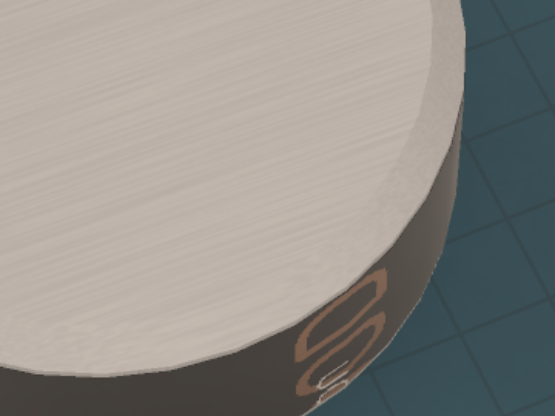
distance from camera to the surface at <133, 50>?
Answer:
36 cm.
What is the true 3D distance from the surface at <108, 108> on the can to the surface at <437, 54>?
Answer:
3.8 cm.
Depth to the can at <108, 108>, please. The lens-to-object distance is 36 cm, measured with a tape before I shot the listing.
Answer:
36 cm.
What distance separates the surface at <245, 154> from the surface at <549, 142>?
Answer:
5.6 cm.
